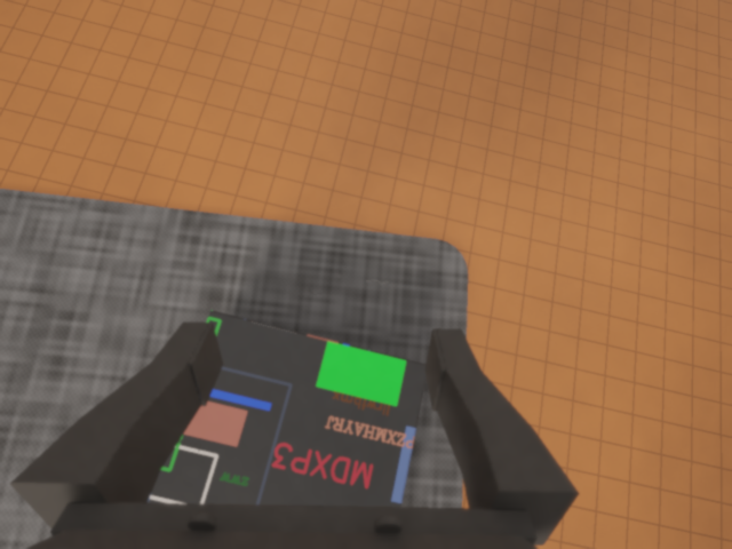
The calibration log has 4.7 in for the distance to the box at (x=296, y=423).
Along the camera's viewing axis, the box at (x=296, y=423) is 4.7 in out.
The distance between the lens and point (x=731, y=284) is 6.7 in.
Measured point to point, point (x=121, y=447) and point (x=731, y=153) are 10.5 in apart.
